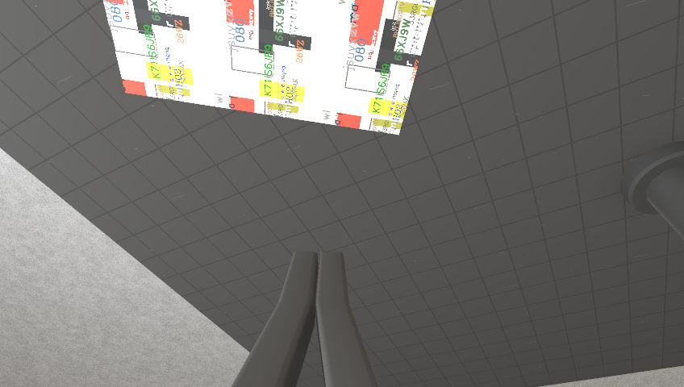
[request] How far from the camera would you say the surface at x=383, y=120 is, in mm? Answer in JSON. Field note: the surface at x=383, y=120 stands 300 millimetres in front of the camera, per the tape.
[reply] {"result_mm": 300}
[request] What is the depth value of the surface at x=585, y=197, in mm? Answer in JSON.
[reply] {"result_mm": 338}
